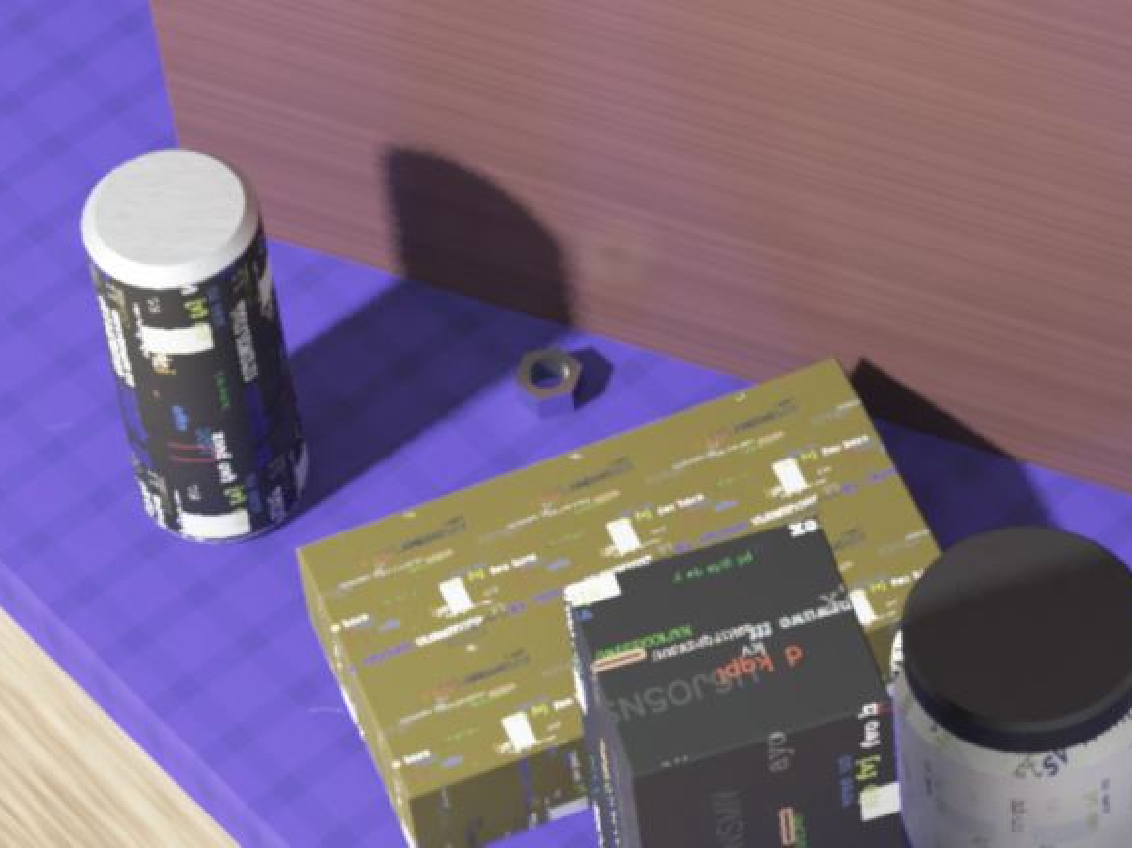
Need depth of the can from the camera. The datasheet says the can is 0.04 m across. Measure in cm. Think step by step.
True size = 4.0 cm (your figure)
Edge pixels: (110, 362), (283, 329)
Apparent size = √((283 − 110)² + (362 − 329)²) = 176 px
Focal length ≈ 6190 px
Depth = focal length × true size ÷ apparent size = 6190 × 4.0 ÷ 176 = 140.7 cm
